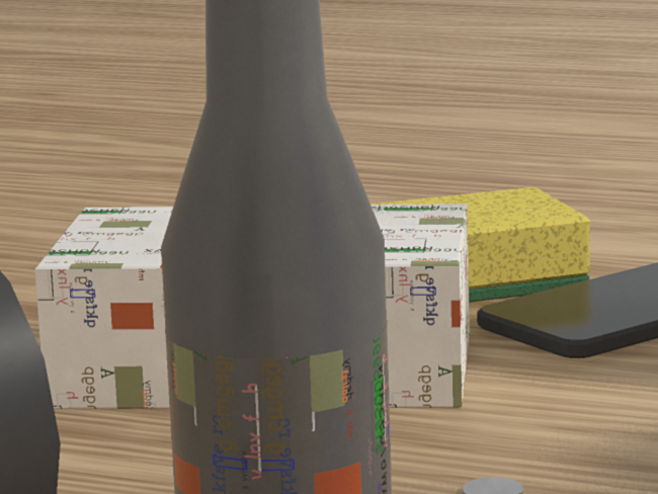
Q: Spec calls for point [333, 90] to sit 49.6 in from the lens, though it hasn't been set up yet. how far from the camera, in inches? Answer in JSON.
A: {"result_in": 59.9}
